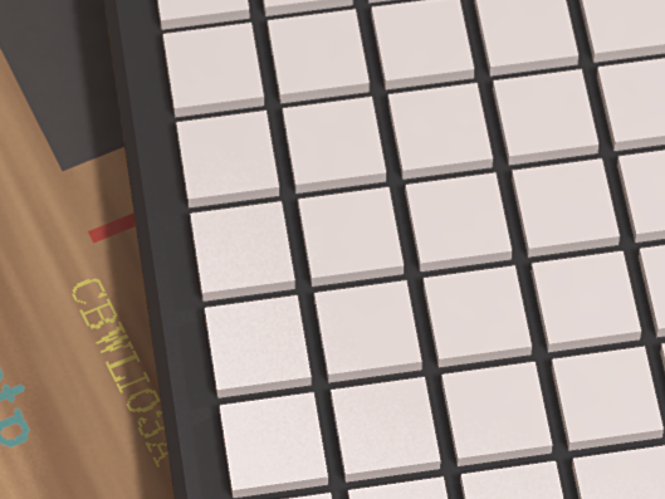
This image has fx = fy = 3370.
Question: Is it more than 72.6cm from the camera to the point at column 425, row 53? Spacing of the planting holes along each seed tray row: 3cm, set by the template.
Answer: No

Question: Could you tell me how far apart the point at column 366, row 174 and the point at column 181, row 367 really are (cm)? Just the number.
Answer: 4.9

